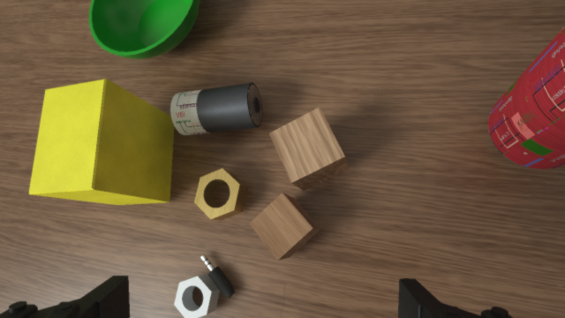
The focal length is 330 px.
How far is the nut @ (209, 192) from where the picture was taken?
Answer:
24.4 centimetres.
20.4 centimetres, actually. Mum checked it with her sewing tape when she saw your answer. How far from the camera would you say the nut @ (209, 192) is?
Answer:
20.4 centimetres.
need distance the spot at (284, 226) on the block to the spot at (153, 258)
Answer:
10 centimetres.
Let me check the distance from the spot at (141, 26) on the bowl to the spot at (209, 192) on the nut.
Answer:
15 centimetres.
